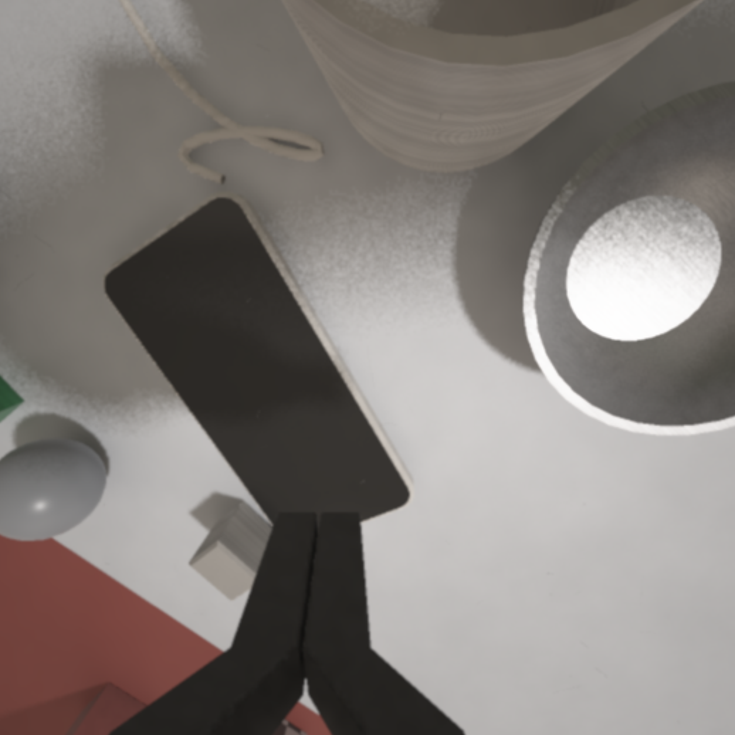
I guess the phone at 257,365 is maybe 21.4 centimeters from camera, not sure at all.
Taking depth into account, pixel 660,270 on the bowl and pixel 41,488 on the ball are 24.4 centimeters apart.
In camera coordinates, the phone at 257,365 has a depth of 15.2 centimeters.
